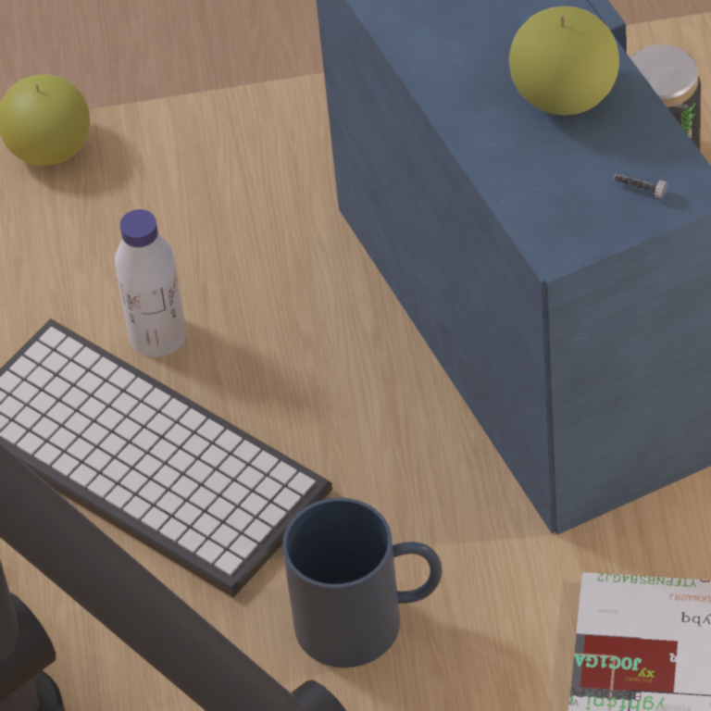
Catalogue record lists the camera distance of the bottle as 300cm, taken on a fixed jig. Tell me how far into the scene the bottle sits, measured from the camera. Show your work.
Distance from the camera ≈ 300.0 cm (from the question)
No estimate is needed, so the answer is 300.0 cm.
